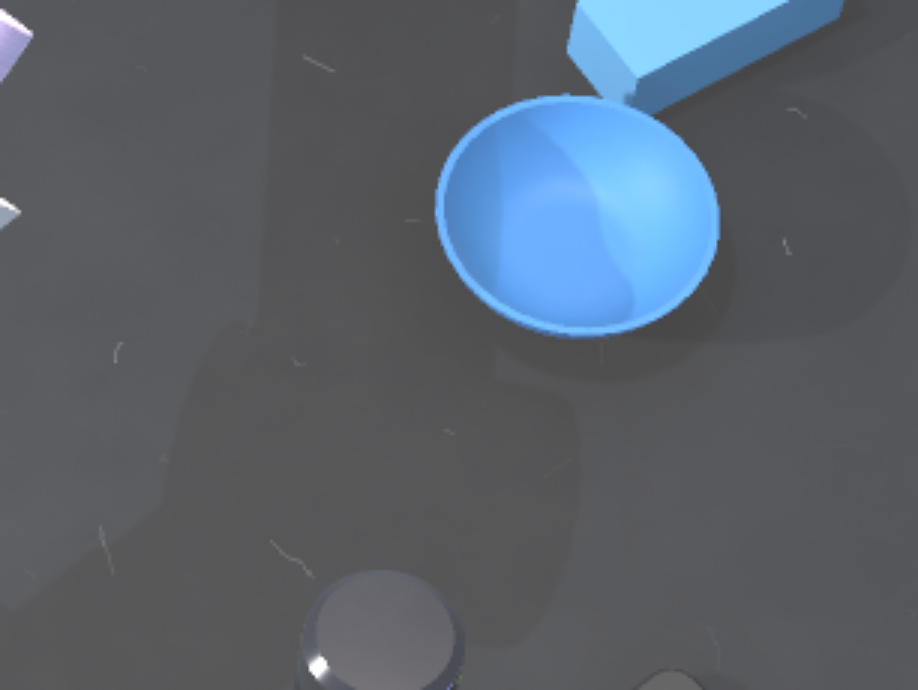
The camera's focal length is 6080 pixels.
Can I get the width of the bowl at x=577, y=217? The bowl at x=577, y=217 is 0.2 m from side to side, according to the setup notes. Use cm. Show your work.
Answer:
Real span: about 20.0 cm (from the question)
Answer: 20.0 cm
